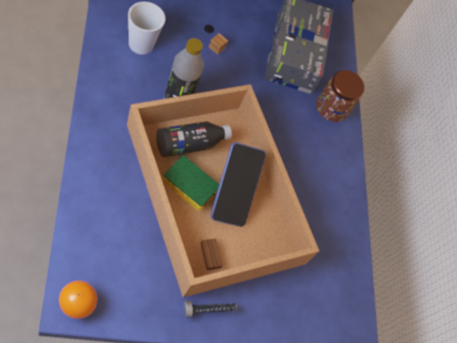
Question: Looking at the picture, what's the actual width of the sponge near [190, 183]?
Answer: About 7 cm across.

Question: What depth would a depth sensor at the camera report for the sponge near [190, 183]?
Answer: It's about 128.7 cm away.

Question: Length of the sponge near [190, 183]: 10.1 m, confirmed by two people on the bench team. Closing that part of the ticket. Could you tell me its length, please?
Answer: I think there's been a mix-up: it looks like 10.1 cm, not 10.1 m.

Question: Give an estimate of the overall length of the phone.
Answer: I'd put the phone at 15.6 cm.

